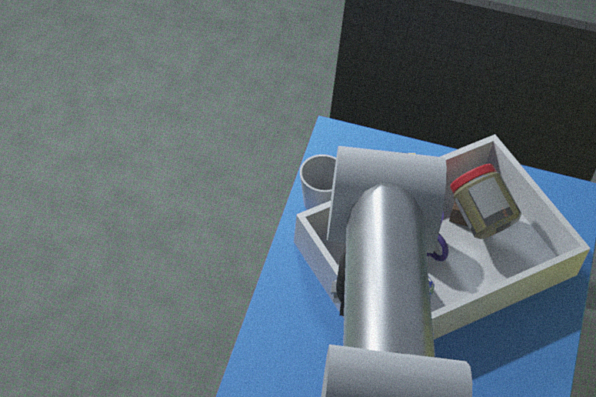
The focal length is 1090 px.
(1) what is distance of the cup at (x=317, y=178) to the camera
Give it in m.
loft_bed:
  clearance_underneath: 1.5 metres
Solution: 1.84
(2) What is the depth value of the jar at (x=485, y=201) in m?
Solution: 1.71
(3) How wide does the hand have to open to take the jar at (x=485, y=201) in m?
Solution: 0.08
